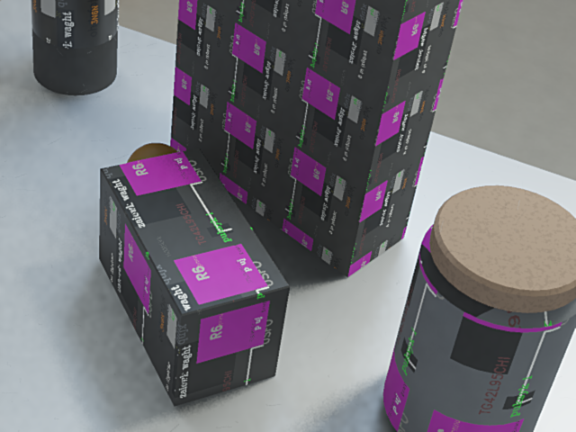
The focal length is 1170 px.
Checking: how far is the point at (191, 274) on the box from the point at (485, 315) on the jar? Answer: around 155 mm
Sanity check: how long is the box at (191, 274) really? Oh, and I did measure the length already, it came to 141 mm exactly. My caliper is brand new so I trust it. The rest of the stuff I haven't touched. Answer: 141 mm
